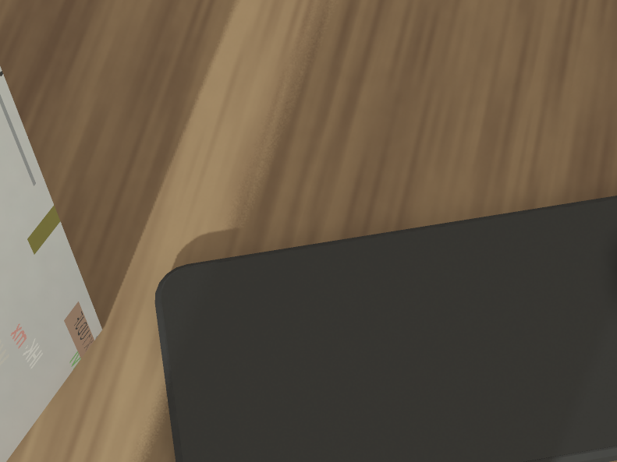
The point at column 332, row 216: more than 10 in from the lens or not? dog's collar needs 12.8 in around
Yes.
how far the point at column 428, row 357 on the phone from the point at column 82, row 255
4 in.
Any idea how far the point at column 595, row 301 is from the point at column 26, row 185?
6.2 in.
